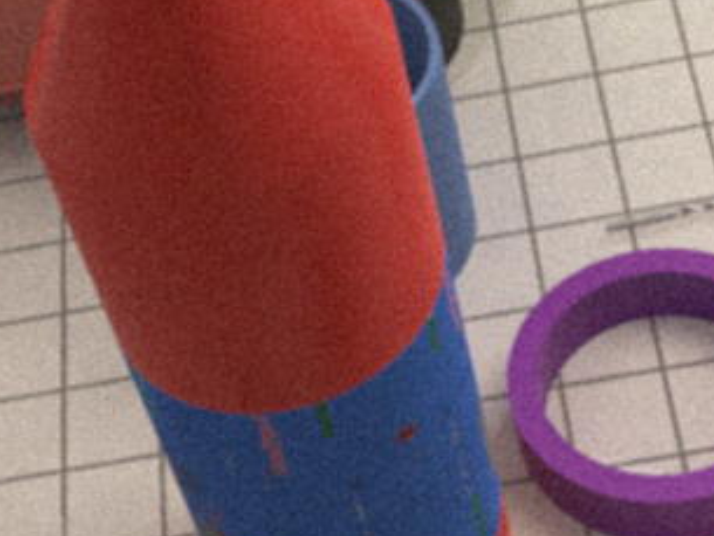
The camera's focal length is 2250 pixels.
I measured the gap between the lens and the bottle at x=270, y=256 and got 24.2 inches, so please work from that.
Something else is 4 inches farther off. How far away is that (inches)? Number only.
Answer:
28.2
